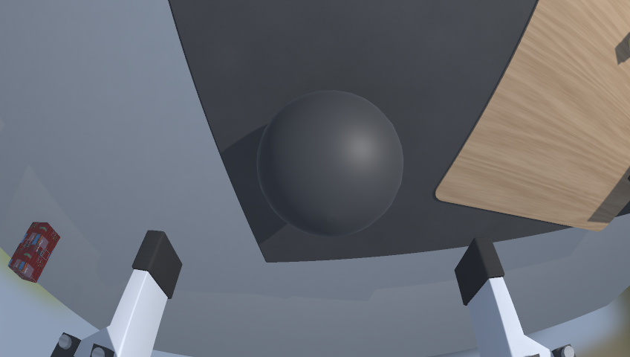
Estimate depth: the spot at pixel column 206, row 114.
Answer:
That's 16 centimetres.
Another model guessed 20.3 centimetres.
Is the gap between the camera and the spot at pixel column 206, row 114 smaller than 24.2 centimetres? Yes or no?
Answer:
Yes.
